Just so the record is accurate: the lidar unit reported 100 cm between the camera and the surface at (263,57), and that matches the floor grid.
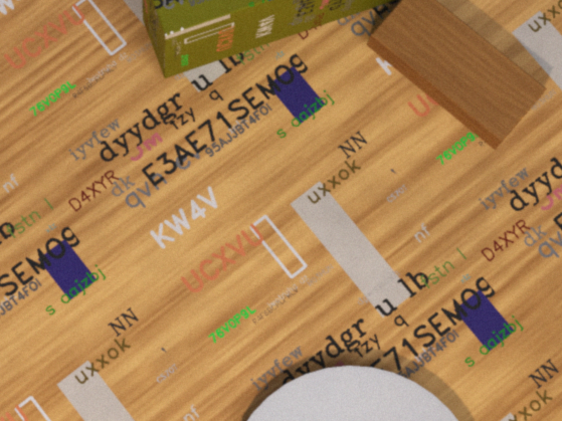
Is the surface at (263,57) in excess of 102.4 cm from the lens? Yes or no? no
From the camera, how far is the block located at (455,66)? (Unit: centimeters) 98.4
